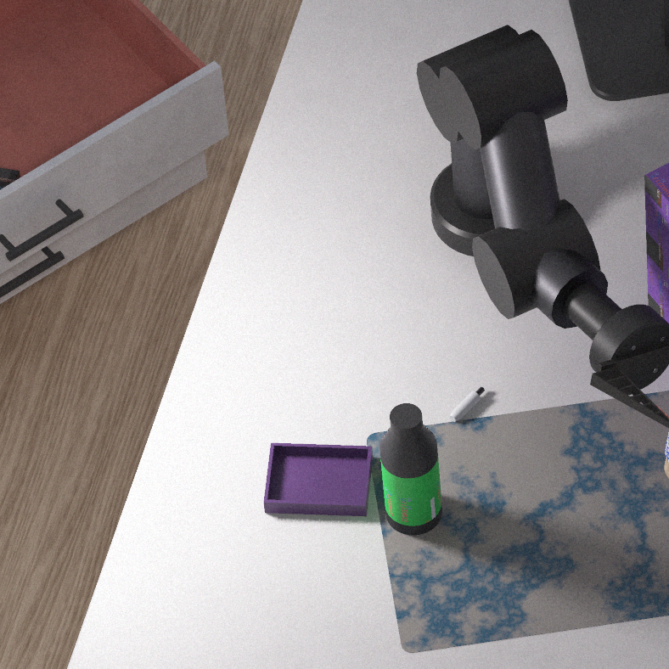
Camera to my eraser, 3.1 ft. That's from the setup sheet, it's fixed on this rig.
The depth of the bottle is 16.8 ft.
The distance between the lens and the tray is 17.1 ft.
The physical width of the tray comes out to 0.3 ft.
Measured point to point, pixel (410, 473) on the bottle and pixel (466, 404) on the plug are 0.6 ft apart.
